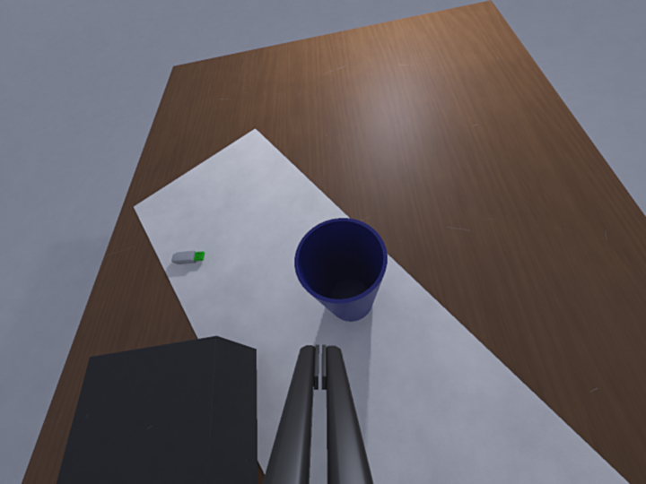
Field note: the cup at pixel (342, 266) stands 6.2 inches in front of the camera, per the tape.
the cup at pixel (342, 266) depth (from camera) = 6.2 inches.
